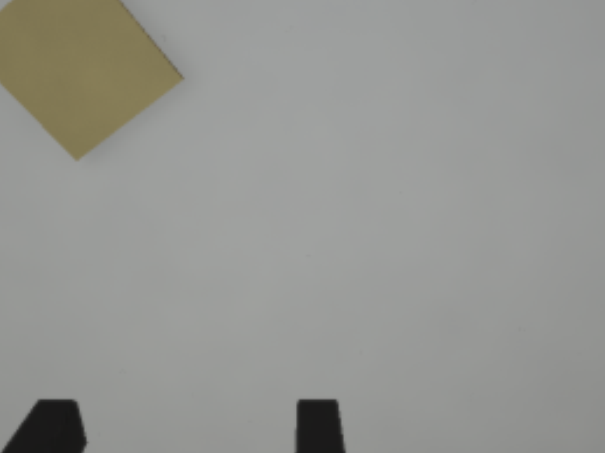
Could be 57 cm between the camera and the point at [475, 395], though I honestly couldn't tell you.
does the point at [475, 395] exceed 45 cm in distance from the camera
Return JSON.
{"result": false}
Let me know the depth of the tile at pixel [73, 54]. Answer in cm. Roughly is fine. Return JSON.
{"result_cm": 26}
